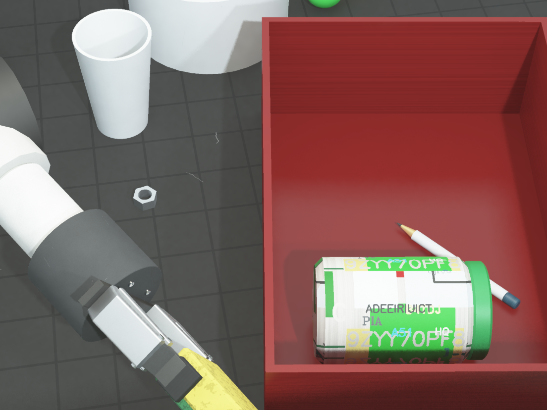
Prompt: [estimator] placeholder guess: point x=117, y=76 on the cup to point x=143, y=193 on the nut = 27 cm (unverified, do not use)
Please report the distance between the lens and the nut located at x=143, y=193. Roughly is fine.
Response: 107 cm

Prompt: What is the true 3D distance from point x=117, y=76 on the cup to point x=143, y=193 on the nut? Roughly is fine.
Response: 11 cm

